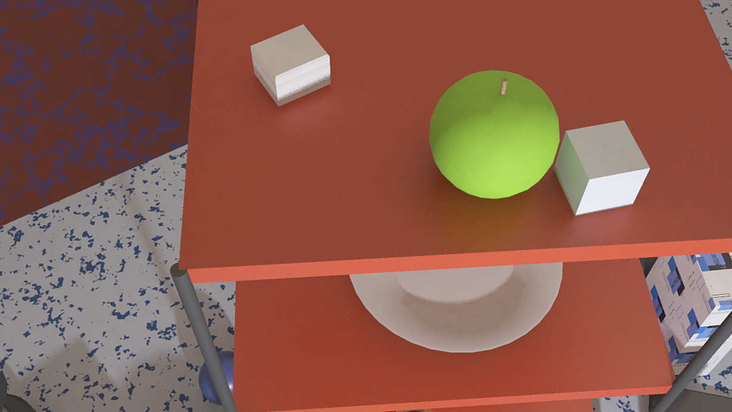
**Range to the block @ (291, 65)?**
~18.7 inches

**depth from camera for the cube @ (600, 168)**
~16.6 inches

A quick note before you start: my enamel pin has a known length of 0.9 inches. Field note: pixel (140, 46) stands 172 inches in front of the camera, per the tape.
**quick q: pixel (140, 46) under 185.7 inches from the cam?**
yes

